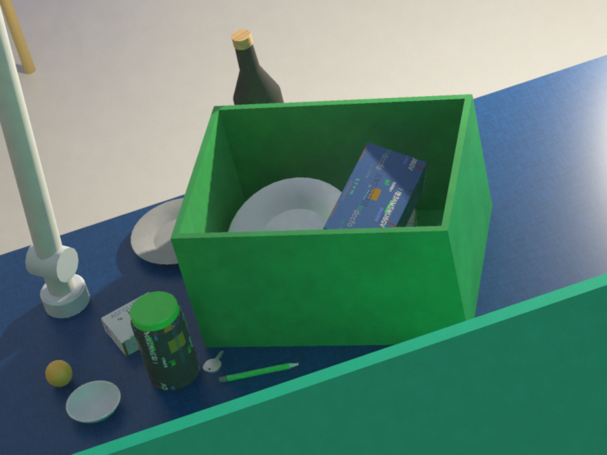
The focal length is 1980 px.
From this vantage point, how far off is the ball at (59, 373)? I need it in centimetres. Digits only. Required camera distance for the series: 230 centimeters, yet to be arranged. 292
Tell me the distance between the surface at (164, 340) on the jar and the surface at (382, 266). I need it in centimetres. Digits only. 33
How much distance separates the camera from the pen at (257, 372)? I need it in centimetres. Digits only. 288
